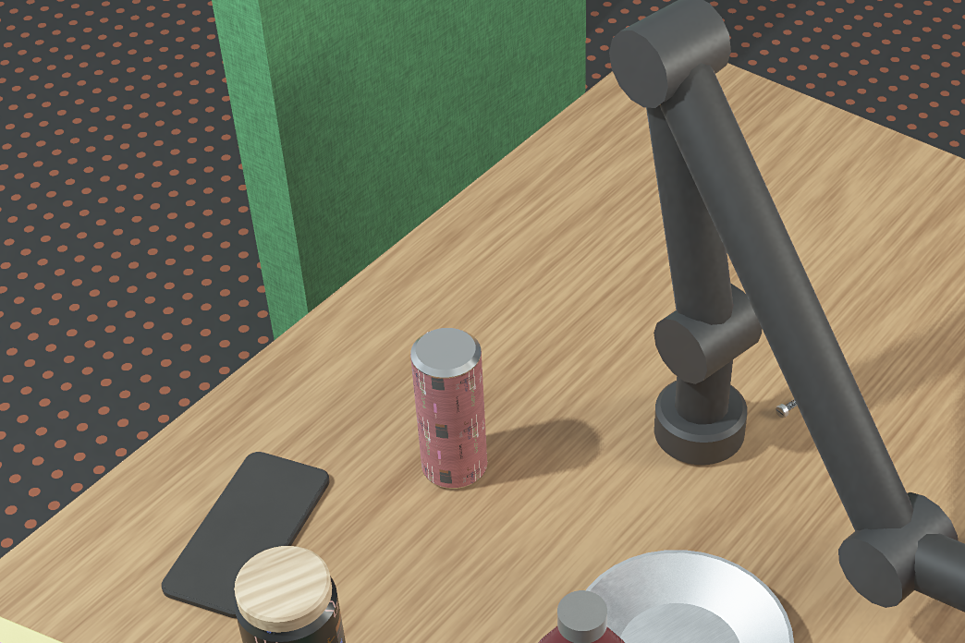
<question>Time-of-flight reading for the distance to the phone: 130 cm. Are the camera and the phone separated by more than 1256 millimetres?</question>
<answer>yes</answer>
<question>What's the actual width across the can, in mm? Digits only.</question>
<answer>54</answer>
